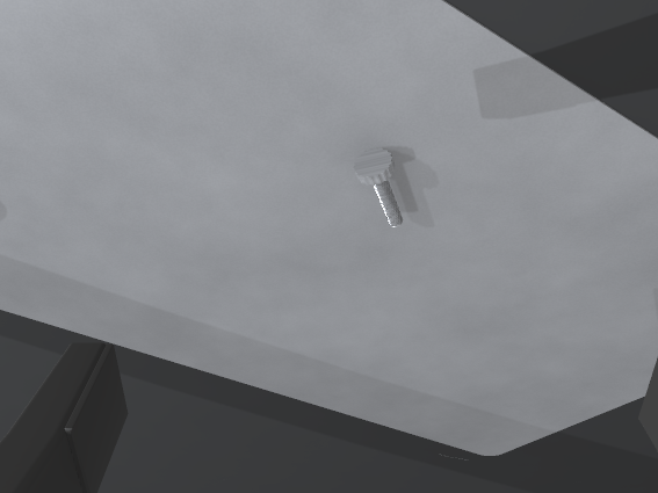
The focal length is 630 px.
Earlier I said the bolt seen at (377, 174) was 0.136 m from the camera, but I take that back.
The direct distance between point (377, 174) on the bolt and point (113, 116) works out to 0.095 m.
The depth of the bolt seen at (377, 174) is 0.221 m.
